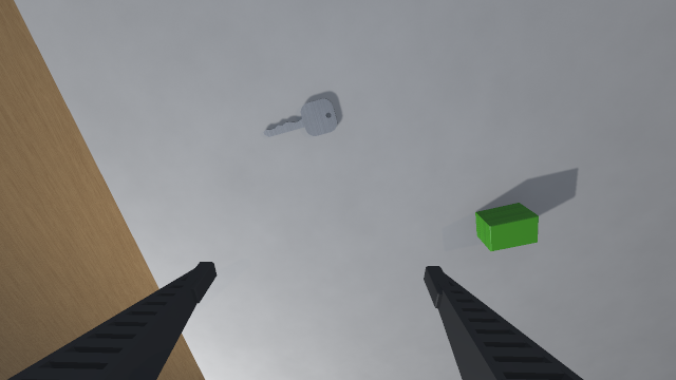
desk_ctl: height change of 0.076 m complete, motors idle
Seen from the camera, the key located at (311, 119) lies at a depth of 0.199 m.
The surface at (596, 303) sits 0.275 m from the camera.
